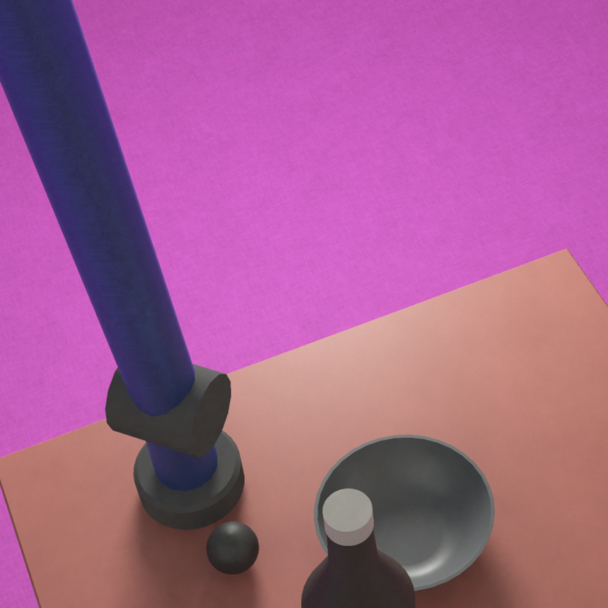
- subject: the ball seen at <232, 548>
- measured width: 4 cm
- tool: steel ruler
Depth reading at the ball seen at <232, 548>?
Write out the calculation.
True size ≈ 4.0 cm (your figure)
Edge pixels: (214, 566), (251, 529)
Apparent size = √((251 − 214)² + (566 − 529)²) = 52 px
Focal length ≈ 1420 px
Depth = focal length × true size ÷ apparent size = 1420 × 4.0 ÷ 52 = 109.2 cm
